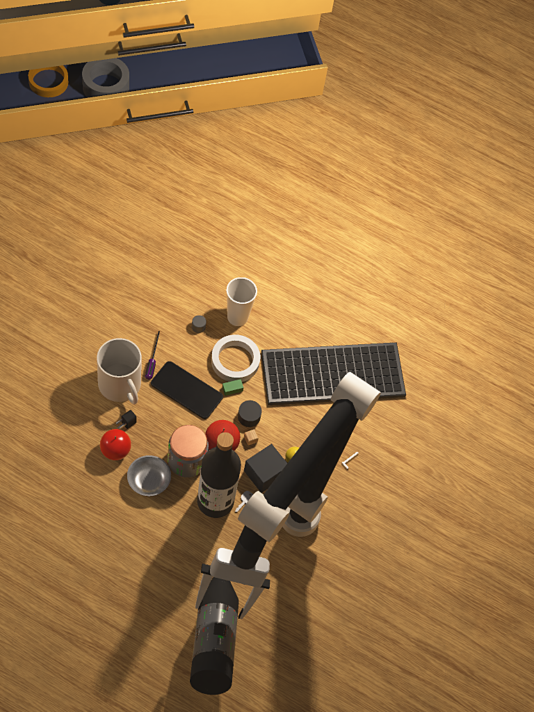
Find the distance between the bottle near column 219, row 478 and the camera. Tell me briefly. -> Estimated at 2.5m.
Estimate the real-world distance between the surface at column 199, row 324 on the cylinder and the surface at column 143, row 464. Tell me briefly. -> Roughly 0.34m.
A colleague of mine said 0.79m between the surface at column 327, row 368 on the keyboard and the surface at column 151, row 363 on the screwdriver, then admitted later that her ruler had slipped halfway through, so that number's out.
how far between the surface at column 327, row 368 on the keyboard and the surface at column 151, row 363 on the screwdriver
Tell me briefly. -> Straight line: 0.38m.
